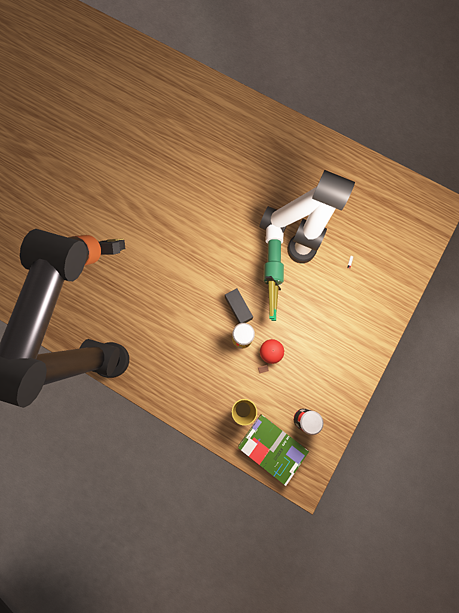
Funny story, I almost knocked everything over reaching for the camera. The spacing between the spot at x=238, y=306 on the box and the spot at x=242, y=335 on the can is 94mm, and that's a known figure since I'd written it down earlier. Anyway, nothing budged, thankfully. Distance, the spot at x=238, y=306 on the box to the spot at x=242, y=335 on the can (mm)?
94mm.
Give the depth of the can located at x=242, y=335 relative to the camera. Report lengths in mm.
Approx. 874mm.
